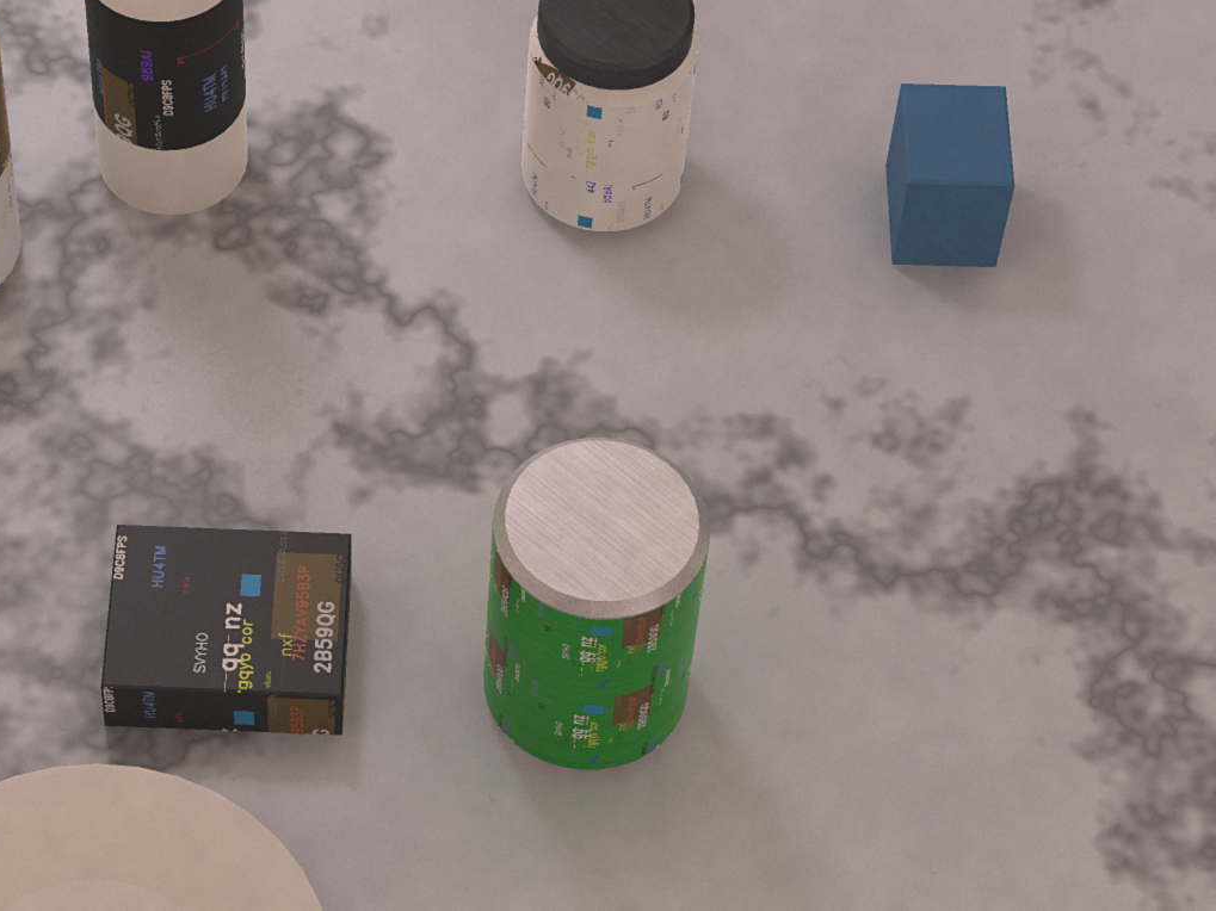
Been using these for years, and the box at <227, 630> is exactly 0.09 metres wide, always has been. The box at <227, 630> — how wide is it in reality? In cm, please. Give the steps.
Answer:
Real span = 9.0 cm (your figure)
No estimate is needed, so the answer is 9.0 cm.
